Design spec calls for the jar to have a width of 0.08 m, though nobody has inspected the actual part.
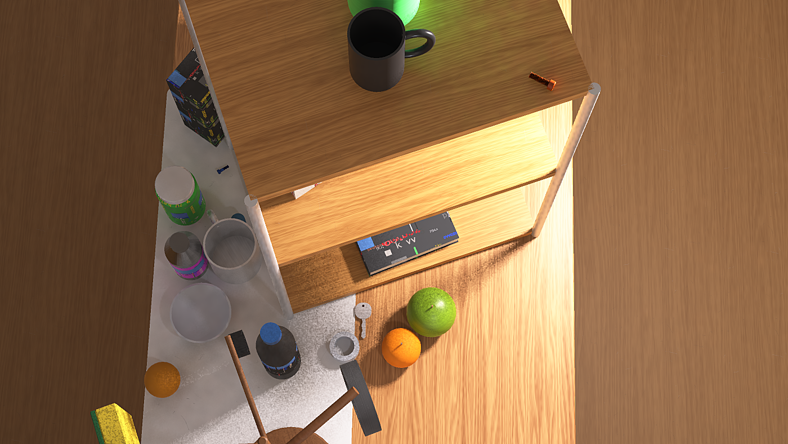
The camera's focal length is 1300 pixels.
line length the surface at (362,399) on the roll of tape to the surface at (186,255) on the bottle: 0.43 m
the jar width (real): 0.06 m
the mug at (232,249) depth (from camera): 2.14 m
